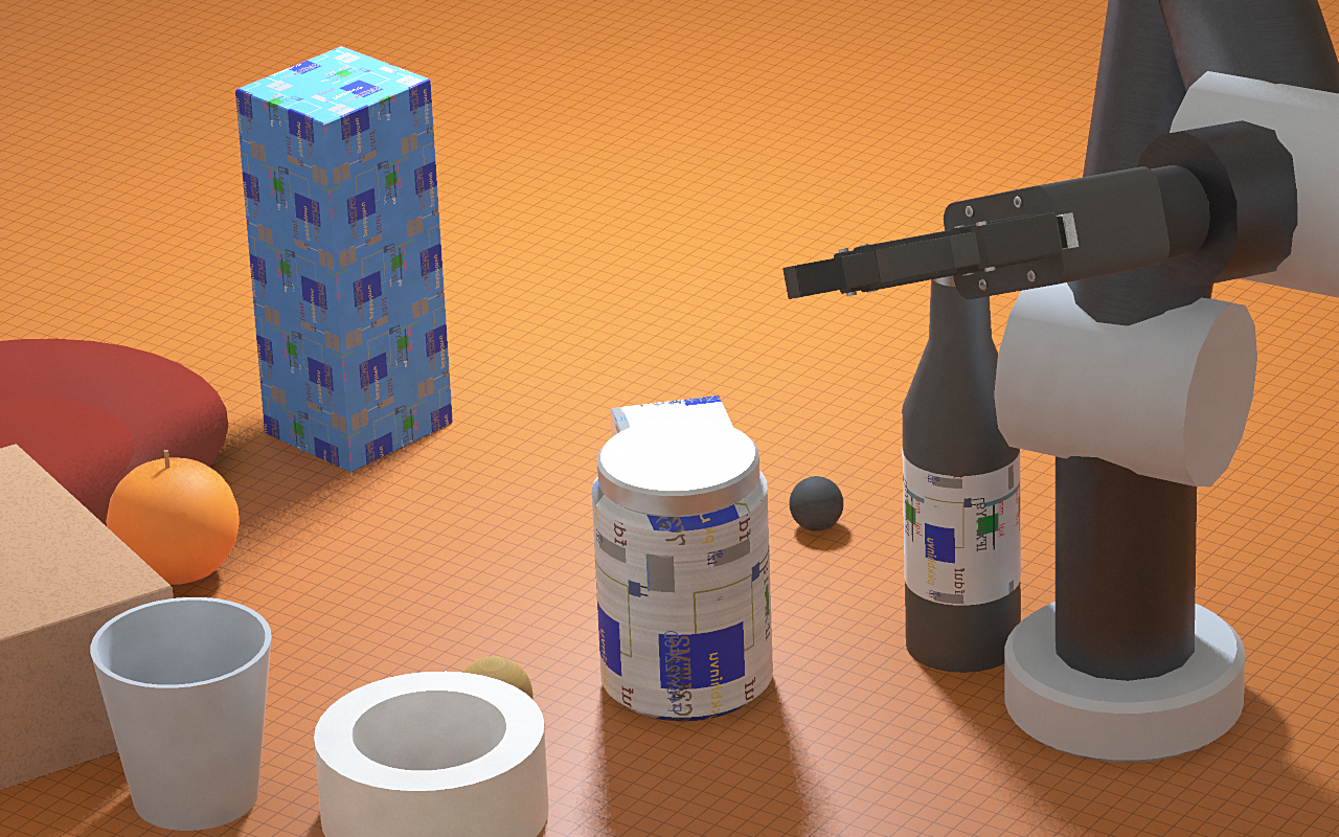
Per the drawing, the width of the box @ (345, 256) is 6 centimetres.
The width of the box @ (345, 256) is 6 centimetres.
